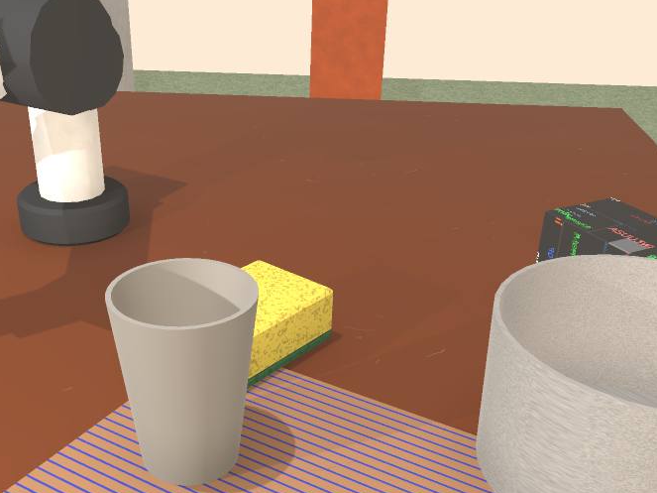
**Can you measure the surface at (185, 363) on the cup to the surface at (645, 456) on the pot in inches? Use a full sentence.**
From the surface at (185, 363) on the cup to the surface at (645, 456) on the pot it is 8.6 in.

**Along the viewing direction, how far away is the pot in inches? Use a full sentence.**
Seen from the camera, the pot lies at a depth of 14.9 in.

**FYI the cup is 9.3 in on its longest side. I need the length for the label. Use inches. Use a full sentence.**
The true length of the cup, not its pixel size, is 9.3 in.

